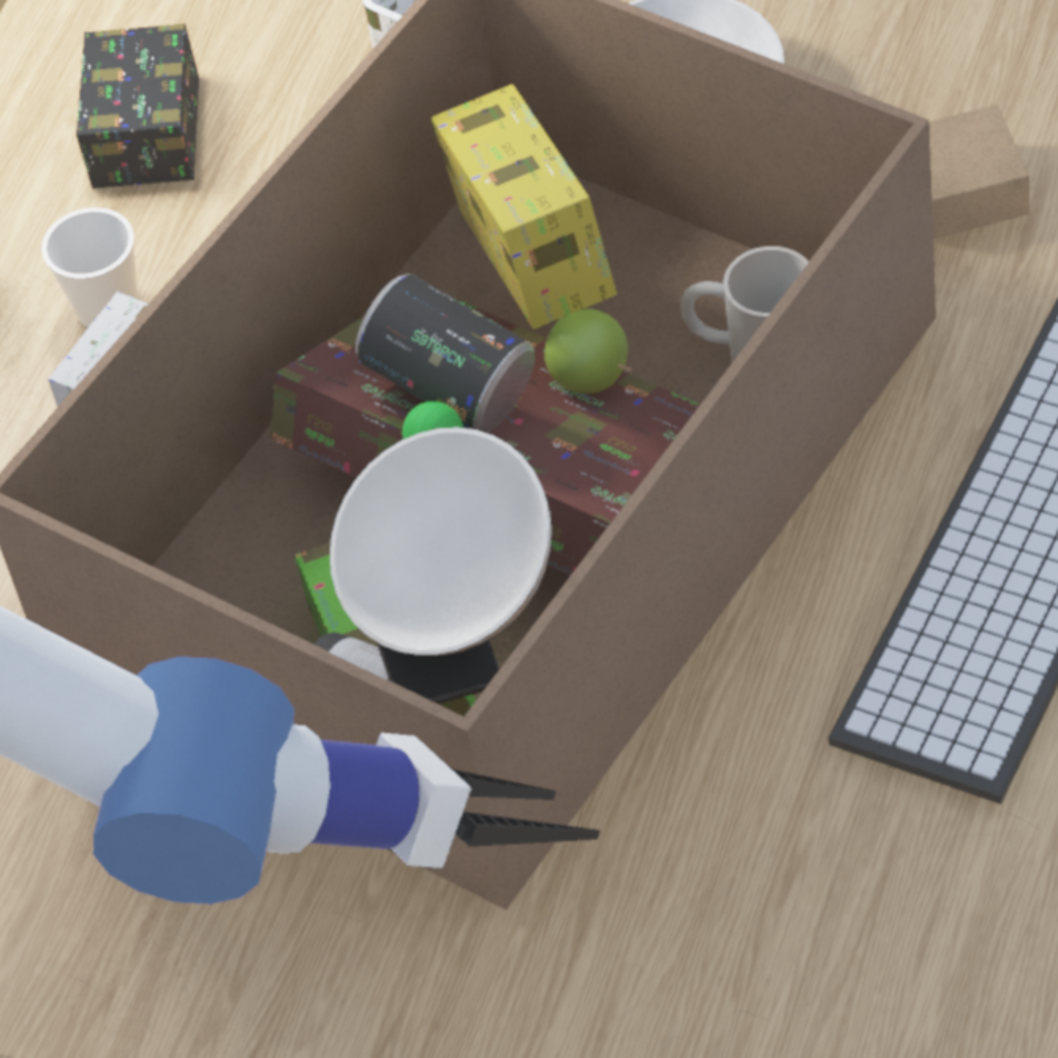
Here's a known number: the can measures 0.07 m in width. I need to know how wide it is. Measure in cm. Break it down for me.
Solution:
Physical size ≈ 7.0 cm (as stated)
No estimate is needed, so the answer is 7.0 cm.
